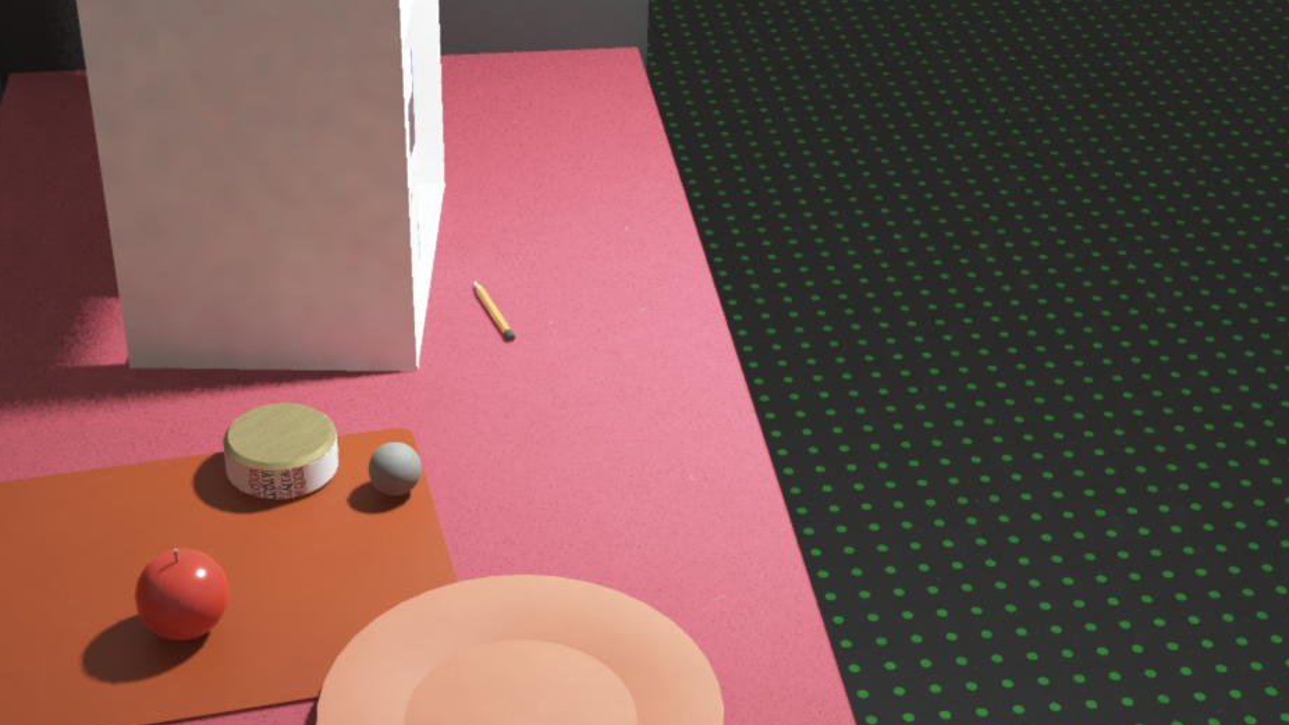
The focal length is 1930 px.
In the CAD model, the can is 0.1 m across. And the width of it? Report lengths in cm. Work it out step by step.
Real size ~ 10.0 cm (as stated)
There's nothing to calculate: the width is 10.0 cm.
